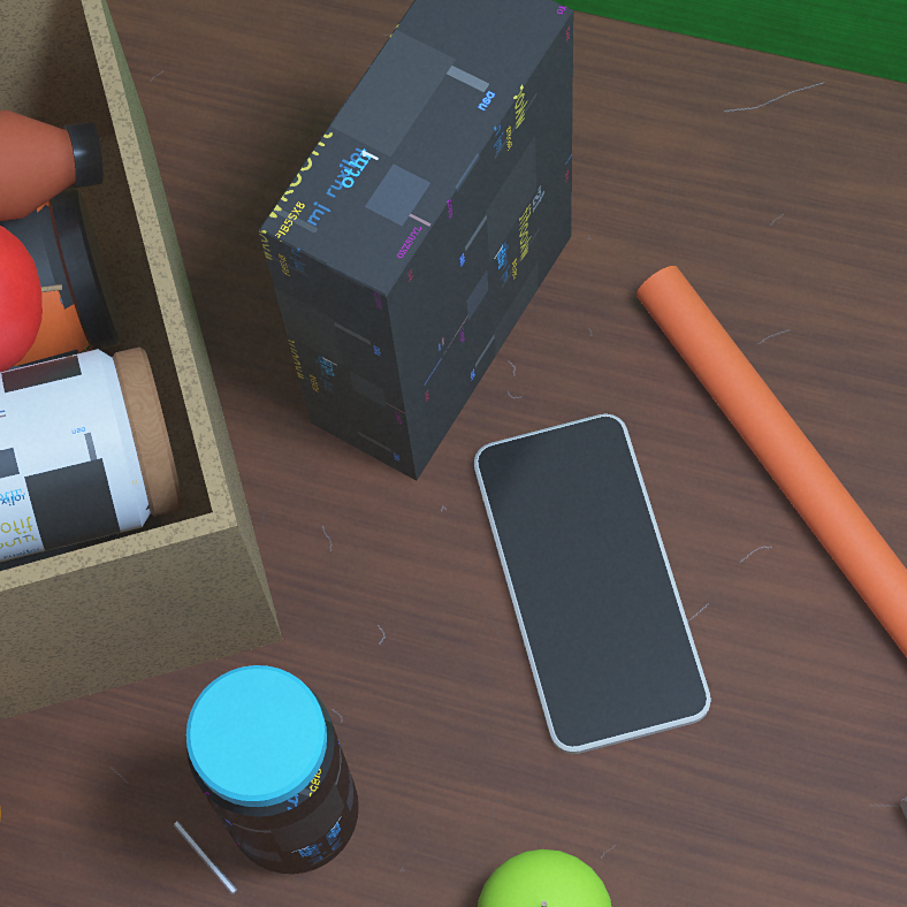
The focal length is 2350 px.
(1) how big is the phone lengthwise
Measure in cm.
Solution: around 15.8 centimeters
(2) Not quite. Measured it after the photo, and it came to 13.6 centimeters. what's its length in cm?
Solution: It's 13.6 centimeters, as stated.
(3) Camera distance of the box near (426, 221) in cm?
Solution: The depth is 82.7 centimeters.
